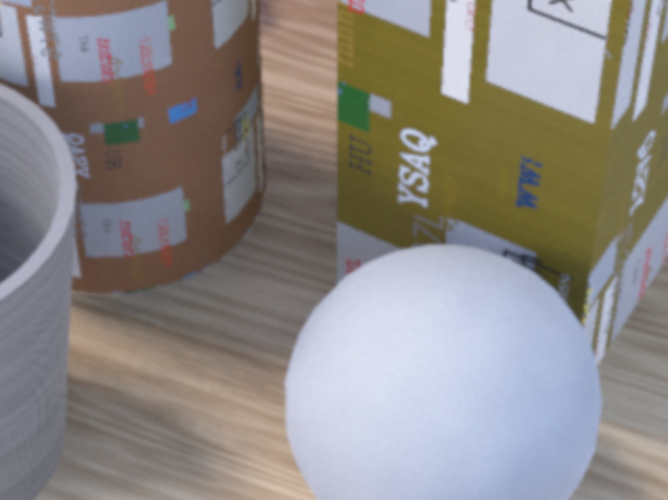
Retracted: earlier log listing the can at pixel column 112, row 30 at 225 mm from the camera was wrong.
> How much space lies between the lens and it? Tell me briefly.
Looks like 422 mm.
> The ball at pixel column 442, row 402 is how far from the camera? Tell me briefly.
393 mm from the camera.
